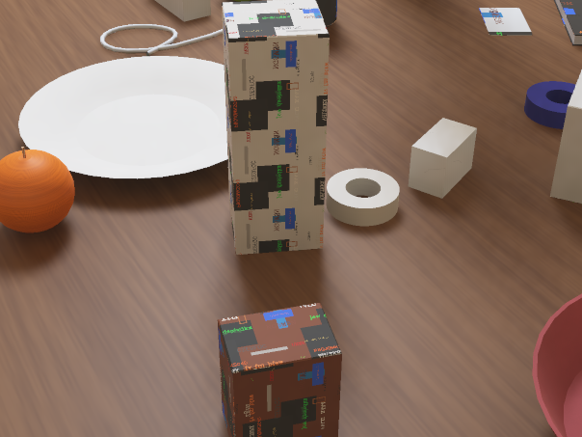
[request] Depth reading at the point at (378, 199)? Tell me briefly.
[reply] Roughly 0.824 metres.
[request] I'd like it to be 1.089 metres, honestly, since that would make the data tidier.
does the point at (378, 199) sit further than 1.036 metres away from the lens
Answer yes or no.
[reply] No.
